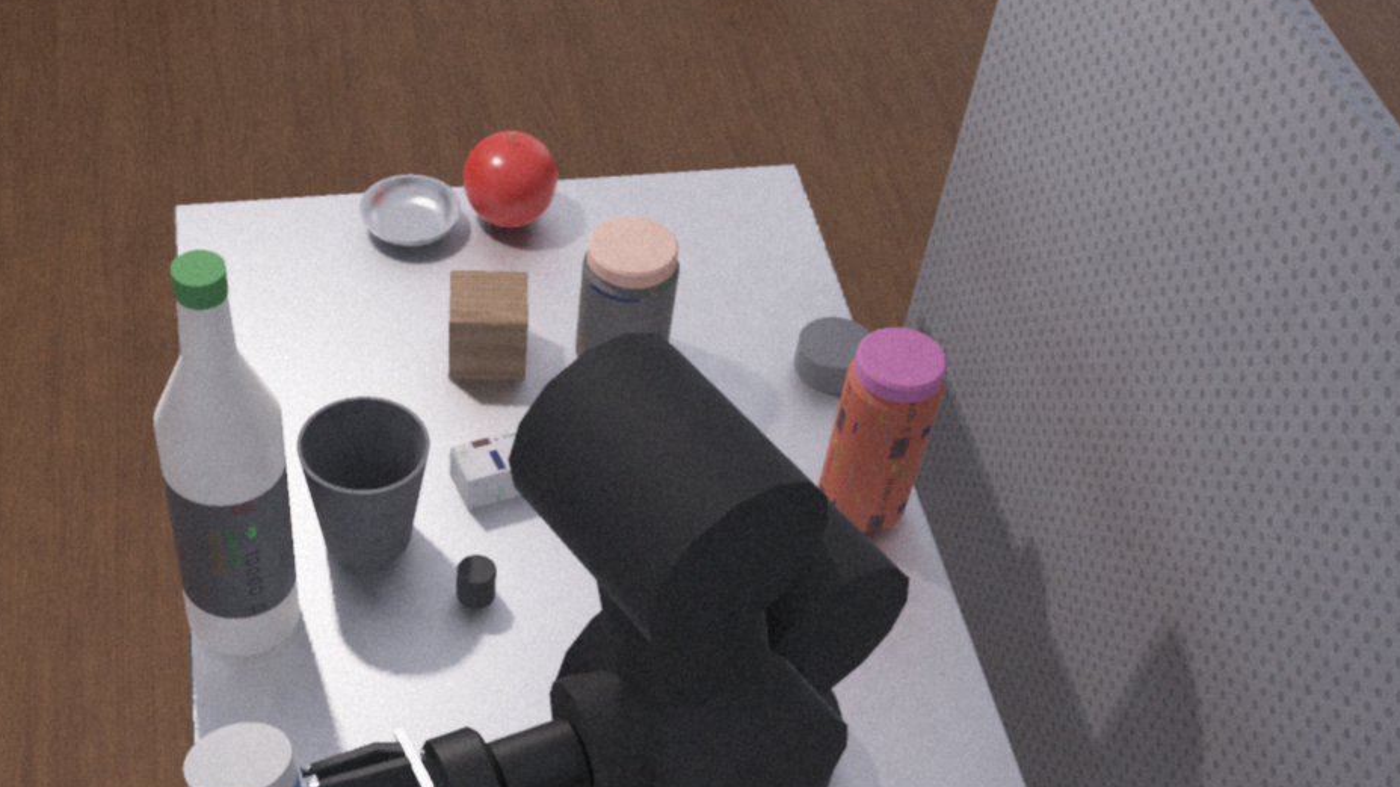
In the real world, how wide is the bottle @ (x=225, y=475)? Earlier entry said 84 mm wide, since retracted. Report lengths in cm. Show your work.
Distance ≈ 103.4 cm
Edge pixels: (161, 459), (284, 445)
Size in the image = √((284 − 161)² + (459 − 445)²) = 124 px
Focal length ≈ 1760 px
Actual size = distance × size in the image ÷ focal length = 103.4 × 124 ÷ 1760 = 7.3 cm
